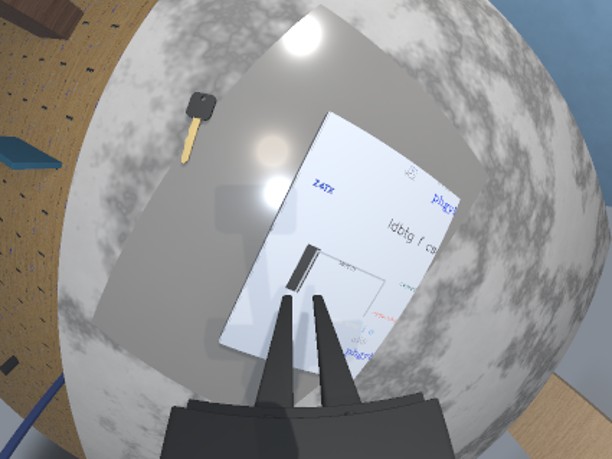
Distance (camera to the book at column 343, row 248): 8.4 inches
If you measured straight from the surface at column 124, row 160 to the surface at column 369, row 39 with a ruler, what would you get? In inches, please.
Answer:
approx. 10.4 inches
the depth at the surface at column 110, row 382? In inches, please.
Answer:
approx. 8.8 inches
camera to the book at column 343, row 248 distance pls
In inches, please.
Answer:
8.4 inches
